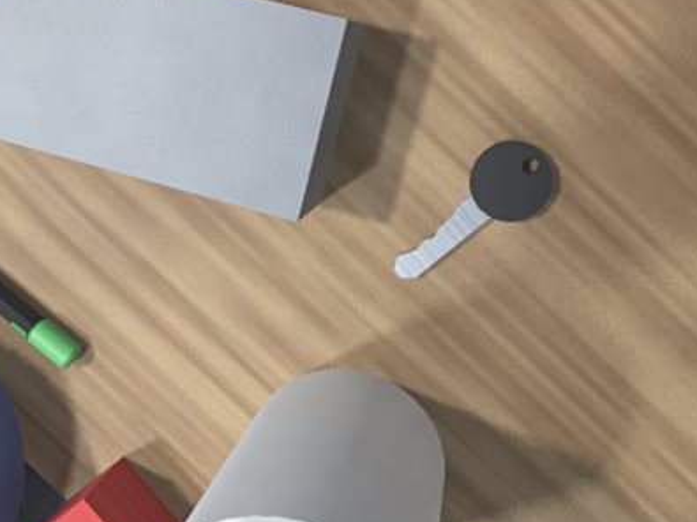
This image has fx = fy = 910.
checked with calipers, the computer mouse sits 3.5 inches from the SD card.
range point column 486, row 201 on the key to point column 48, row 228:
4.8 inches
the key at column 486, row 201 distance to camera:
9.1 inches
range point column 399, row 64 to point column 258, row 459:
4.1 inches
